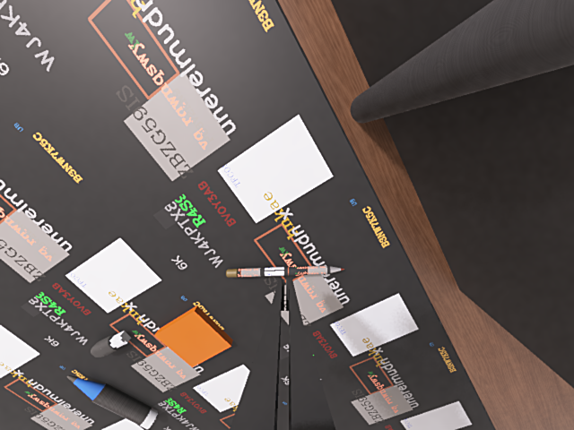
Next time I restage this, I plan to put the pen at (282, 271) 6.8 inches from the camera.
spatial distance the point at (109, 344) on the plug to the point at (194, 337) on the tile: 3.6 inches.
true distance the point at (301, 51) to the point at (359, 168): 3.7 inches.
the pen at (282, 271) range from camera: 7.7 inches.
